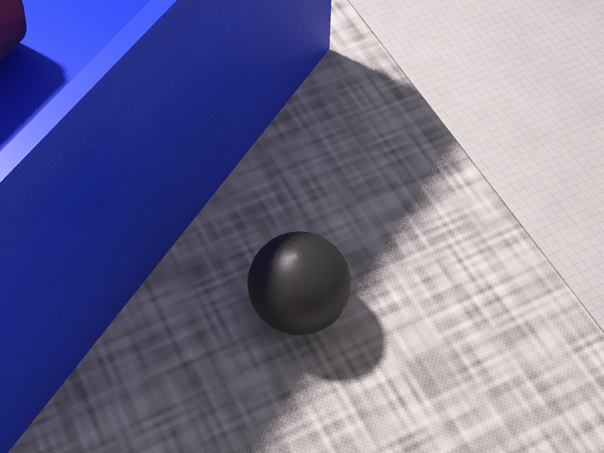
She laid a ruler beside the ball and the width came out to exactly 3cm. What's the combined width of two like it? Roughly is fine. 6cm
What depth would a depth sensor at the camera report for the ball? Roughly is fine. 27cm
